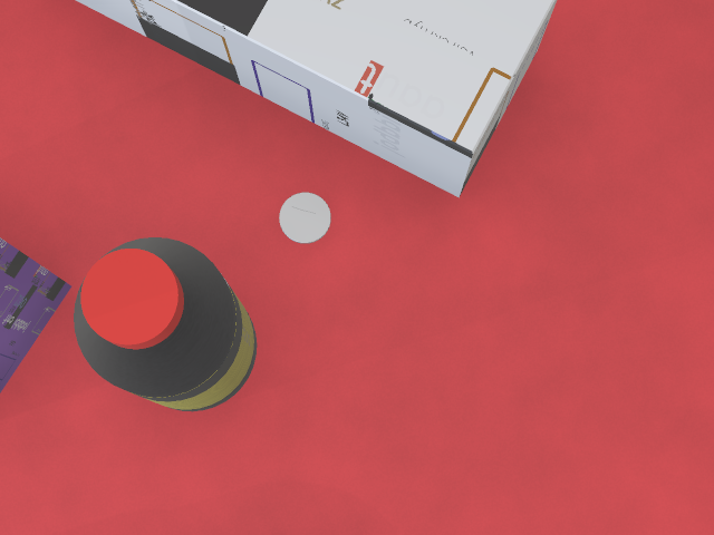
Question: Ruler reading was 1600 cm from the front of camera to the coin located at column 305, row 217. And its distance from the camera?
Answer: It looks closer to 55.4 cm, so I'd double-check that 1600 cm.

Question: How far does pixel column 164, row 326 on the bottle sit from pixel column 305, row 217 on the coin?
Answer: 16.2 cm

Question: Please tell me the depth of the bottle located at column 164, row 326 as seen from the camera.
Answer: 40.1 cm

